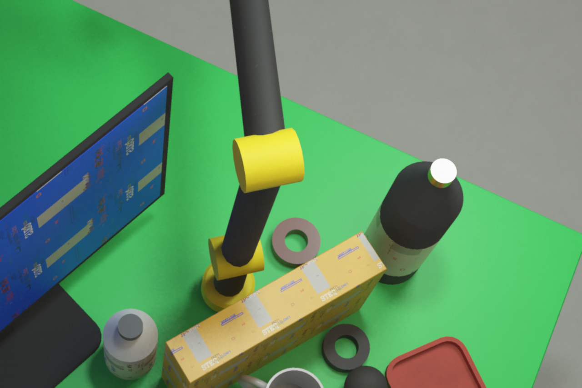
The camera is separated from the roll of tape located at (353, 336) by 160 centimeters.
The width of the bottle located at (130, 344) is 6 centimeters.
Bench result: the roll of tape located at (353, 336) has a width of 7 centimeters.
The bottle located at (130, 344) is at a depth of 156 centimeters.
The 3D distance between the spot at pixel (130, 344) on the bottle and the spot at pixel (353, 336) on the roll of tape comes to 34 centimeters.
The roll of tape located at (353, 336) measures 7 centimeters across.
